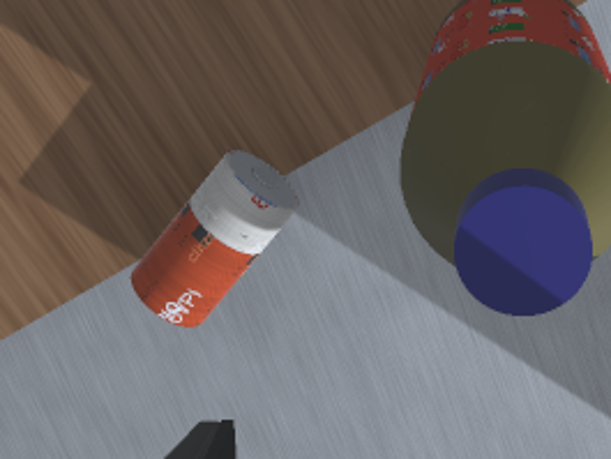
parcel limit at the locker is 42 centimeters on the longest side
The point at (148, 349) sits 48.7 centimeters from the camera.
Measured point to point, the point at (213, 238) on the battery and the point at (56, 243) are 7.9 centimeters apart.
